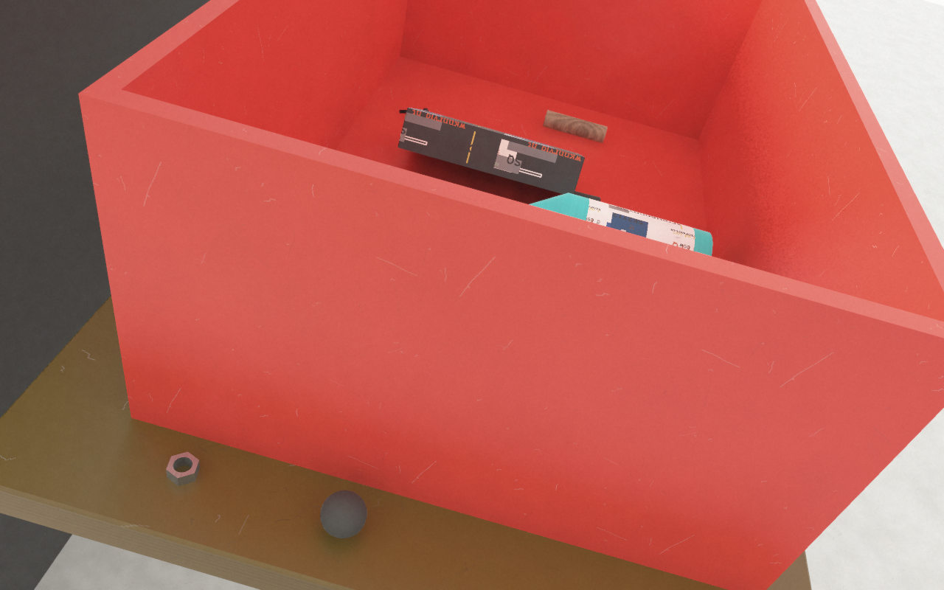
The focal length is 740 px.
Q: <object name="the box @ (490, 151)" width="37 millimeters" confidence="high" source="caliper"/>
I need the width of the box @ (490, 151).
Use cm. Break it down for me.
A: Real size = 3.7 cm (given)
So the width is 3.7 cm.
